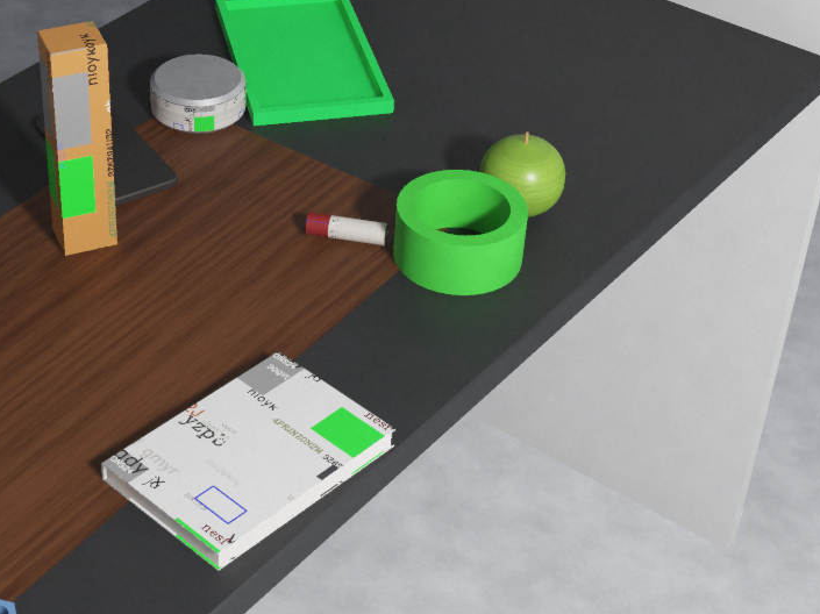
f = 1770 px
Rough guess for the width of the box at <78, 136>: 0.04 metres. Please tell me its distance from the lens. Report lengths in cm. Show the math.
Physical size: about 5.0 cm
Endpoints: (45, 140), (110, 135)
Size in the image = sqrt((110 - 45)^2 + (140 - 135)^2) = 65 px
Depth = focal length * physical size / size in the image = 1770 * 5.0 / 65 = 136.2 cm
